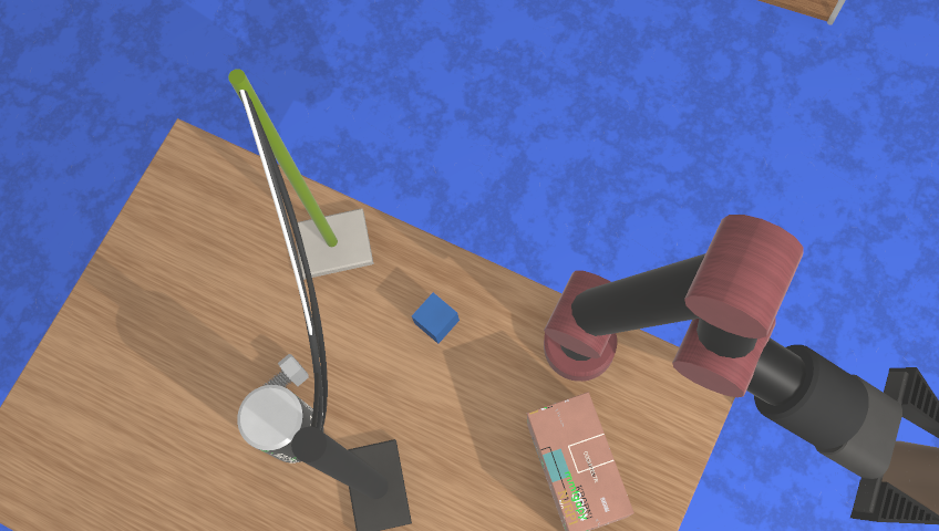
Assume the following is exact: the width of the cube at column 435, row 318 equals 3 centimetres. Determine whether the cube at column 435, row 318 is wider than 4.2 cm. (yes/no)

no

